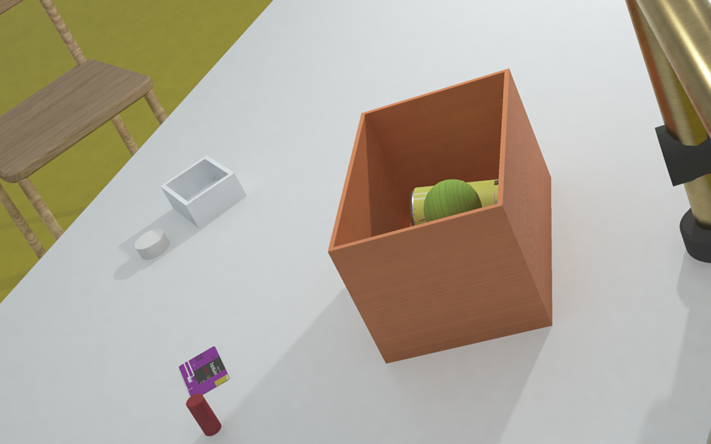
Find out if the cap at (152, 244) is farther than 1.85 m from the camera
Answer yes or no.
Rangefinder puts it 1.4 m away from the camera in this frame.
No.
